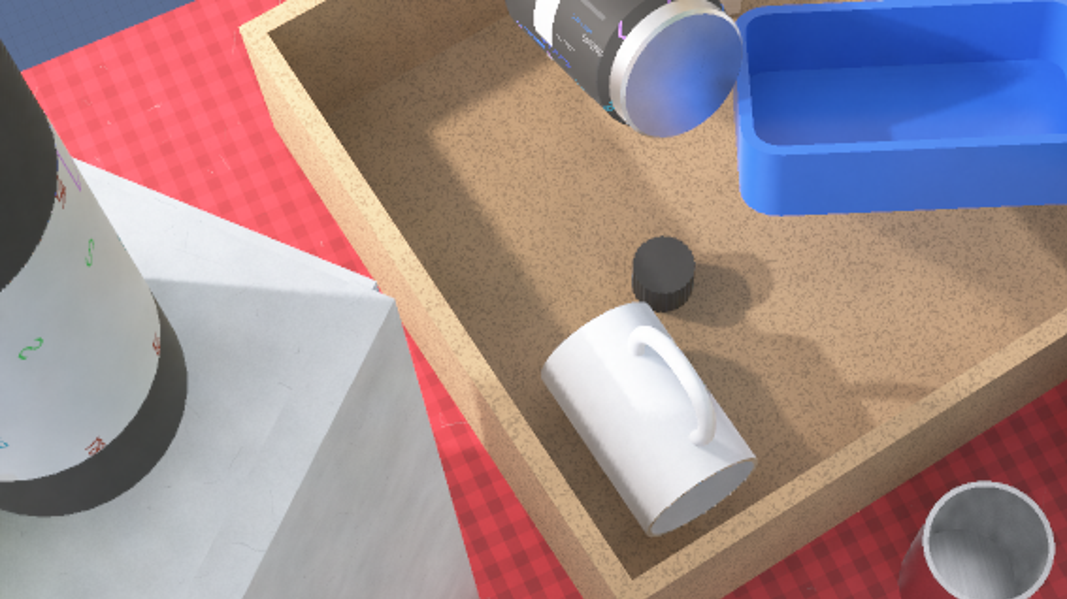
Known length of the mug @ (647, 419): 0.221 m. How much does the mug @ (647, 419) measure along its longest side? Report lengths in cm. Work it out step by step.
True size ≈ 22.1 cm (as stated)
There's nothing to calculate: the length is 22.1 cm.
